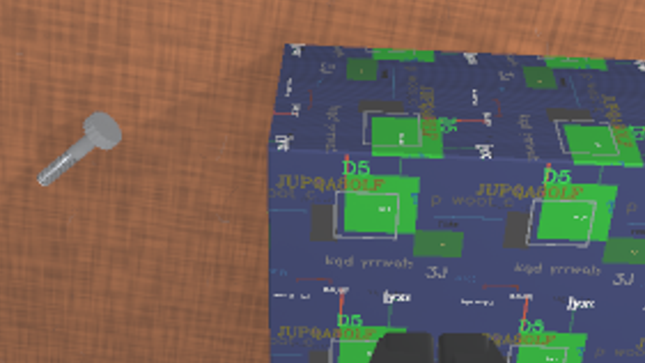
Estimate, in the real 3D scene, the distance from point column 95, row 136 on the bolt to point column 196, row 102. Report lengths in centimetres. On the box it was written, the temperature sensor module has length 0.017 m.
About 3.9 cm.
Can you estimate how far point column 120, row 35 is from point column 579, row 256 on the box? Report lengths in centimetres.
About 18.2 cm.
